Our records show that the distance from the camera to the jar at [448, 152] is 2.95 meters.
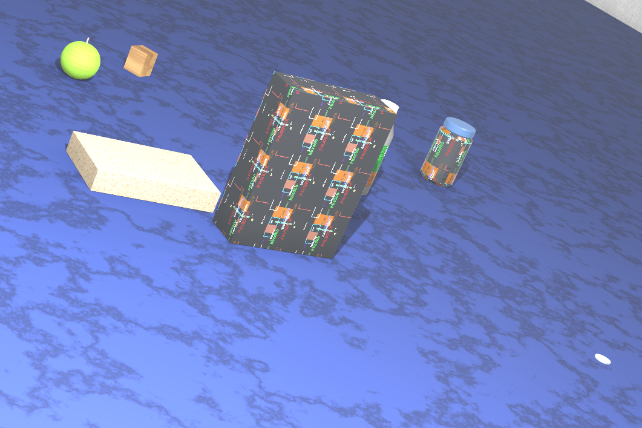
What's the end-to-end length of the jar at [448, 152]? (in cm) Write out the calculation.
Depth ≈ 295.0 cm (as stated)
Opposite edges: (433, 182), (462, 121)
Size in pixels = √((462 - 433)² + (182 - 121)²) = 68 px
Focal length ≈ 1280 px
True size = depth · size in pixels / focal length = 295.0 · 68 / 1280 = 15.7 cm
